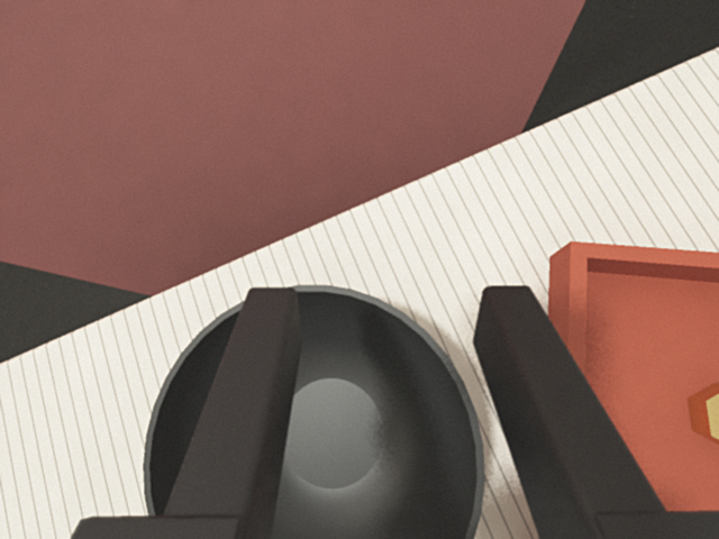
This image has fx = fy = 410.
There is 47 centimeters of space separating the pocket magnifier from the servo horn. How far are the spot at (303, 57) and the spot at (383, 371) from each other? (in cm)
49.8 centimeters
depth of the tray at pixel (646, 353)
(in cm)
20.8 centimeters
